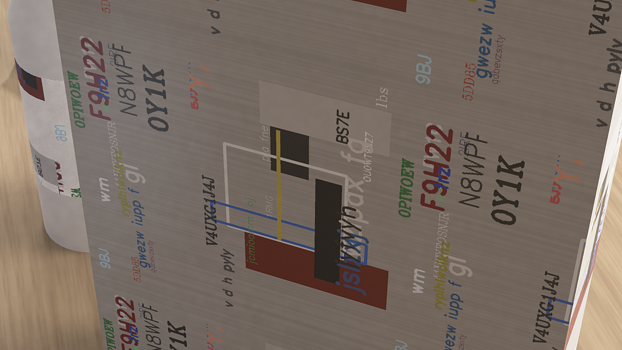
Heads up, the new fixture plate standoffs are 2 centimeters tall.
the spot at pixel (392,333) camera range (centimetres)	48
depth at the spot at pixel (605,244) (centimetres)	67
